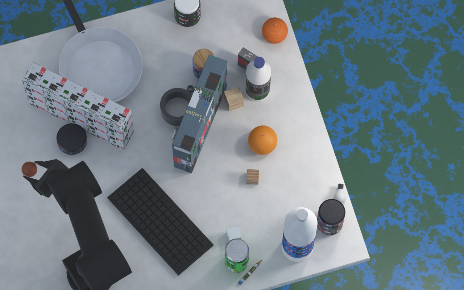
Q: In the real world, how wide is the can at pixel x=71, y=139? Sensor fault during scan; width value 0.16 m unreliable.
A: roughly 0.09 m
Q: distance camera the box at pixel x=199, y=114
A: It's 4.95 m away.
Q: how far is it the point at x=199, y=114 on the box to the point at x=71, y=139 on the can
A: 0.4 m or so.
